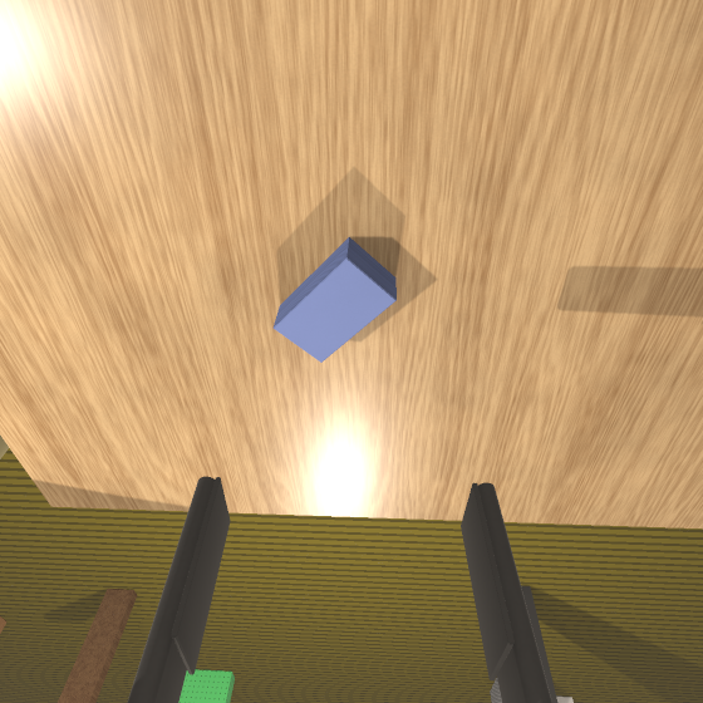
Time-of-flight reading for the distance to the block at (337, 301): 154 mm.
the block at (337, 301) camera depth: 154 mm
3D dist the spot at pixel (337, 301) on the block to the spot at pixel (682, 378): 138 mm
